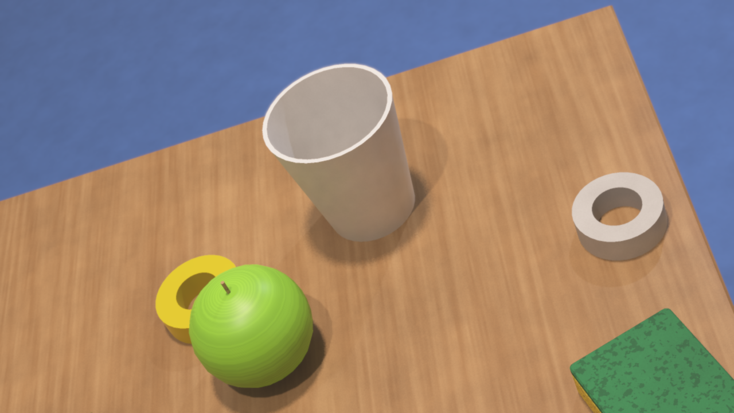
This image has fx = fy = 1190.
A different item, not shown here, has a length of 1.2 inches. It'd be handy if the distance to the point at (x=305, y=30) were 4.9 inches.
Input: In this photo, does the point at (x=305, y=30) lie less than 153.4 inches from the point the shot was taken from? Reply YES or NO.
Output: YES
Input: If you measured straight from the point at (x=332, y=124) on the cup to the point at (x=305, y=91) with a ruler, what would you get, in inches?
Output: approx 1.4 inches
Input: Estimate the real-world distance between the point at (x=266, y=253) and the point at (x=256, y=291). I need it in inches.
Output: Estimated: 4.8 inches.
